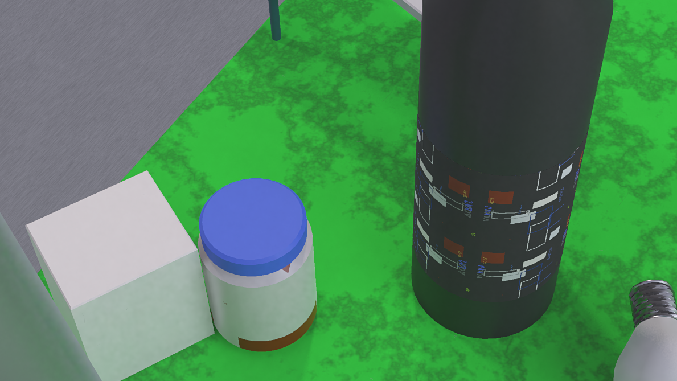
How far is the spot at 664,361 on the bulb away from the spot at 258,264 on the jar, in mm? 221
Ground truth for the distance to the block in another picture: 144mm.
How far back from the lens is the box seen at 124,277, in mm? 652
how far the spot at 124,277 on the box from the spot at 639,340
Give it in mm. 281
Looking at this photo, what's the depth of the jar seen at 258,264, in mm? 651
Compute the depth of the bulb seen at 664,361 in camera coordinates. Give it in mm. 649
